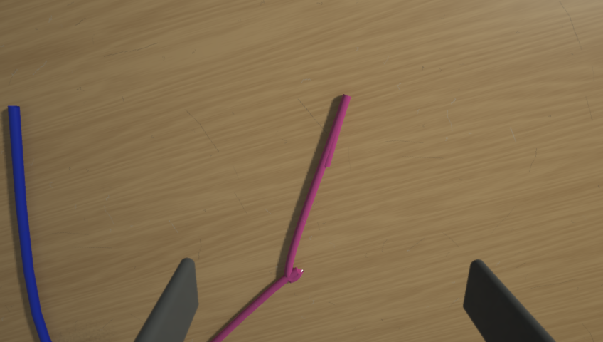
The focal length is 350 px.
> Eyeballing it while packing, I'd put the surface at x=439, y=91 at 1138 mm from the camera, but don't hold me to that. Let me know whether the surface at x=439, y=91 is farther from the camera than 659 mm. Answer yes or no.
no
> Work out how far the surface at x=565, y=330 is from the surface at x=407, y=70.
221 mm
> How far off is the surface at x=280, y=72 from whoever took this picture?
199 mm
